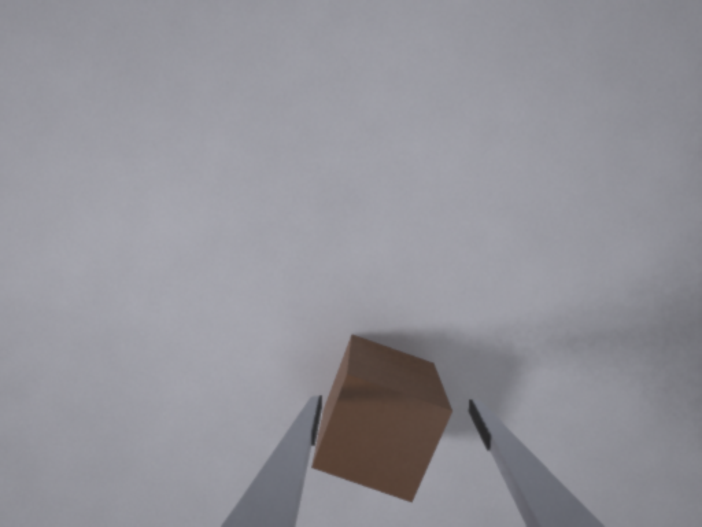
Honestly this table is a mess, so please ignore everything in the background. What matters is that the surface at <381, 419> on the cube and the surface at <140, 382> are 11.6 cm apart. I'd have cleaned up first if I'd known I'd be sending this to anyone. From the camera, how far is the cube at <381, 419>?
13.4 cm
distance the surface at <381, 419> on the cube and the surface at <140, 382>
11.6 cm
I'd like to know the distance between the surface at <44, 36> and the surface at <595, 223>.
23.2 cm
